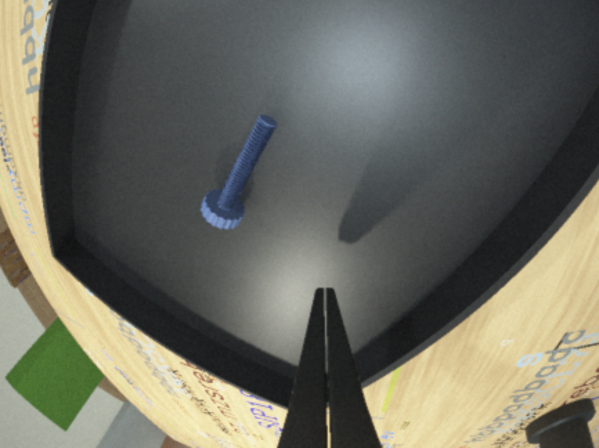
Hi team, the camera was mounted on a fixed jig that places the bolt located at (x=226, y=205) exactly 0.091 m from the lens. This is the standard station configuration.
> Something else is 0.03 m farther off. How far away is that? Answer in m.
0.121
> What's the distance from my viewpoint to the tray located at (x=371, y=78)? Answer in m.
0.069
